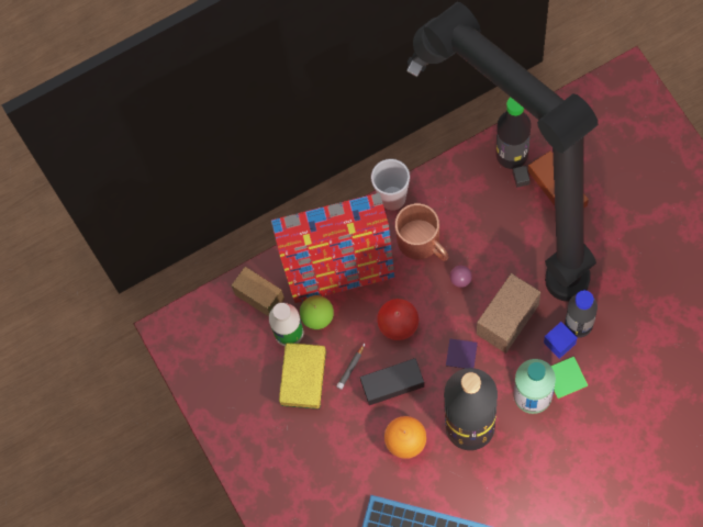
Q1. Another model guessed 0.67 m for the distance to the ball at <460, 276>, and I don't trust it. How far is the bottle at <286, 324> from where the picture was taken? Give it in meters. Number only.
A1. 3.01

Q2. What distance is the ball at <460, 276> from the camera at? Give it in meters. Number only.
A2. 3.1

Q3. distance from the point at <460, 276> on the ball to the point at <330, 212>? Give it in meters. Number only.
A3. 0.33

